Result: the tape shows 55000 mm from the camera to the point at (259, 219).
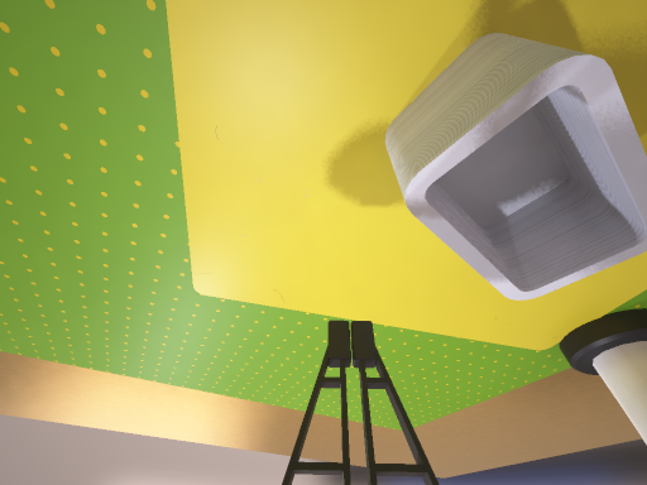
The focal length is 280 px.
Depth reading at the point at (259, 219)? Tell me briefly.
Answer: Roughly 187 mm. The 55000 mm figure must have the wrong number or unit.
